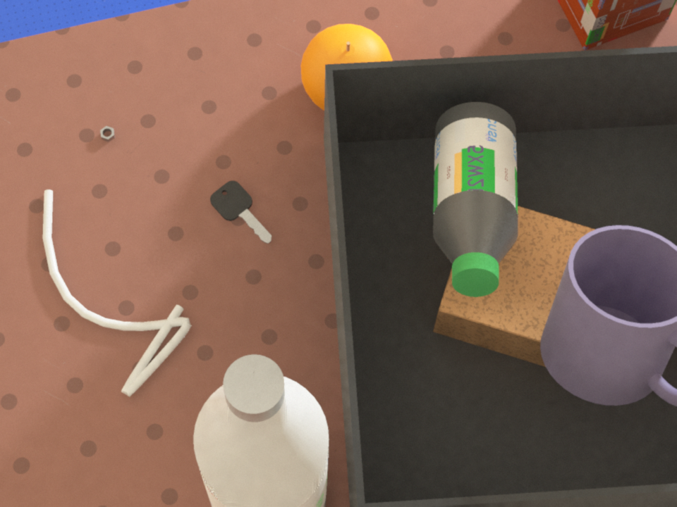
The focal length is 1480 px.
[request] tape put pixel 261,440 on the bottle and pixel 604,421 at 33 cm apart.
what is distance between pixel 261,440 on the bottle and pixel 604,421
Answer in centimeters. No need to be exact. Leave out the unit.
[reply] 33
